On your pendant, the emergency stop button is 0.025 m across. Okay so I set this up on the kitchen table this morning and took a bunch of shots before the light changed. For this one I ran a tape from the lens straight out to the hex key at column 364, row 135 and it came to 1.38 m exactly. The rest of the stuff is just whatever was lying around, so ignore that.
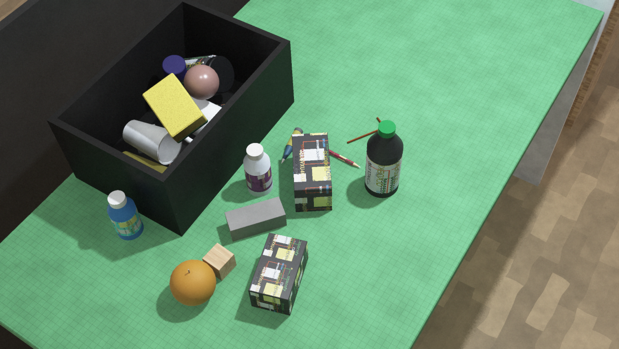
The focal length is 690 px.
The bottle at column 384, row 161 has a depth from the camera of 1.2 m.
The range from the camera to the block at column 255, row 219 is 1.23 m.
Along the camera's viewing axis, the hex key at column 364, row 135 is 1.38 m out.
